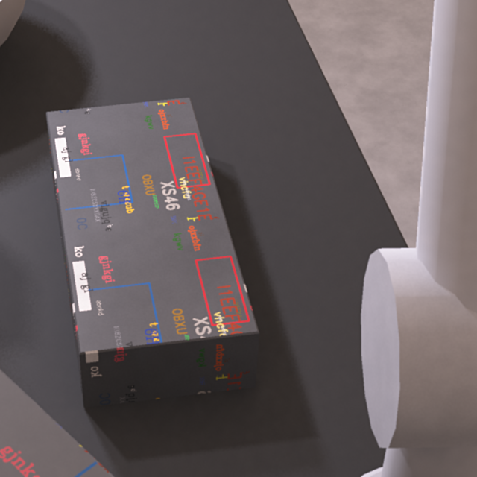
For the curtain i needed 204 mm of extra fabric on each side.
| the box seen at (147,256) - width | 86 mm |
